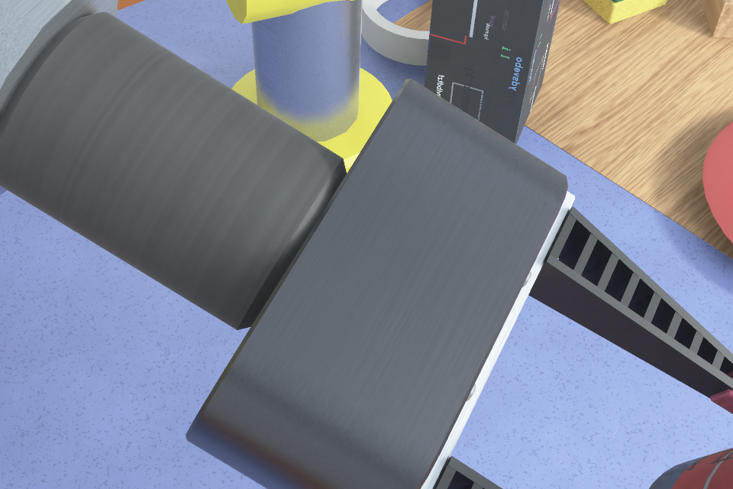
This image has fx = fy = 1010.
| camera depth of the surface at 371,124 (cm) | 63.6 |
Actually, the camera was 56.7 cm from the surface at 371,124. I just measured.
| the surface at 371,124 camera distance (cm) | 56.7 |
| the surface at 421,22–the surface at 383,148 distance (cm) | 47.2 |
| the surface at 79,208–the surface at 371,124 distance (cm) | 36.2 |
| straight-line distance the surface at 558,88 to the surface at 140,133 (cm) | 46.6 |
